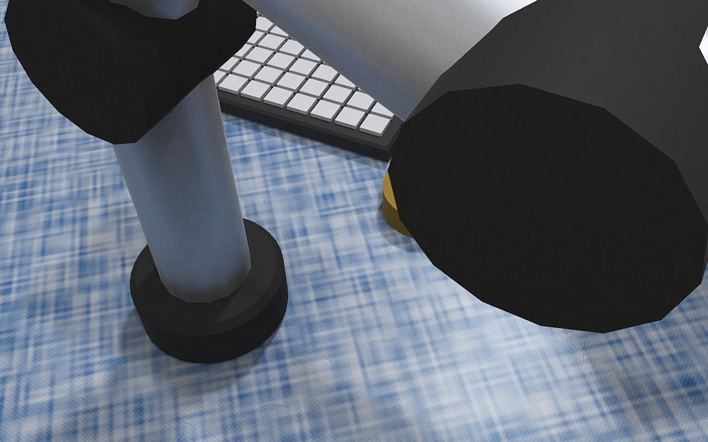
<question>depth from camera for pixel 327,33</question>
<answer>6.6 inches</answer>
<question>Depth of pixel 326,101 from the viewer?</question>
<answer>20.1 inches</answer>
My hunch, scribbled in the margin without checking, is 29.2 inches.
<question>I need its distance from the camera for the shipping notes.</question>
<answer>20.1 inches</answer>
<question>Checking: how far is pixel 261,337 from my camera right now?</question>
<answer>15.3 inches</answer>
